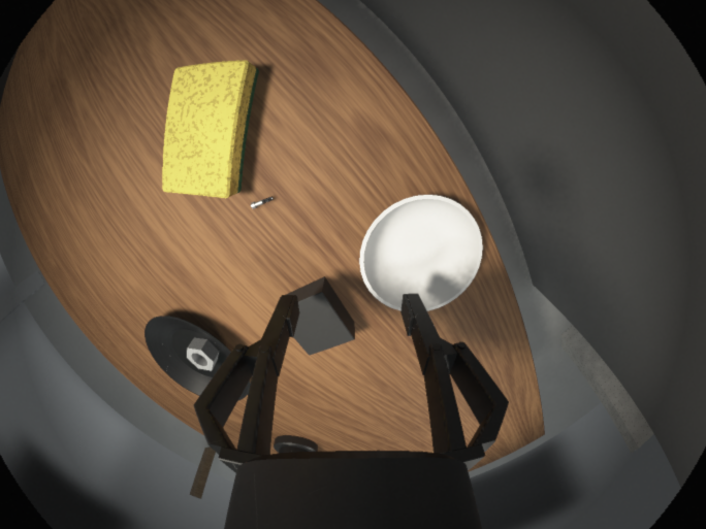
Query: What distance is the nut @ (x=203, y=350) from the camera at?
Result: 25.2 cm.
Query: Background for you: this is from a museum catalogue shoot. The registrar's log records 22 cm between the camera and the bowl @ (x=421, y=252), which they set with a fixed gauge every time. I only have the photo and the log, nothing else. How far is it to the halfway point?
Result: 11 cm.
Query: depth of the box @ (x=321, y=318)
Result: 22.1 cm.
